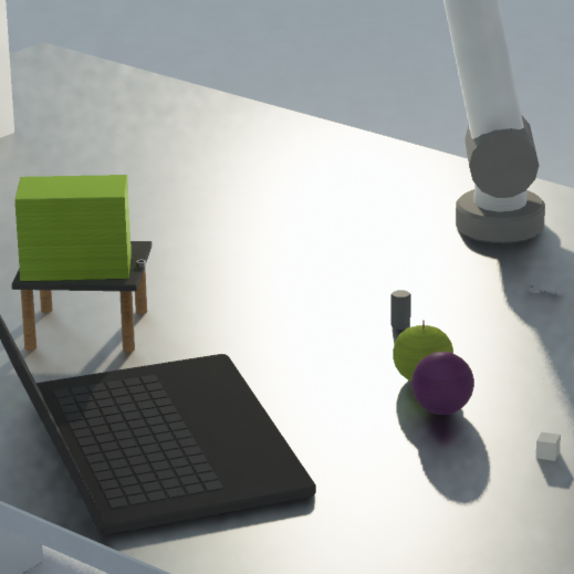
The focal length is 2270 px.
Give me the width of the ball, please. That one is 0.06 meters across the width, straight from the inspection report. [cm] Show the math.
Real size ≈ 6.0 cm (as stated)
So the width is 6.0 cm.
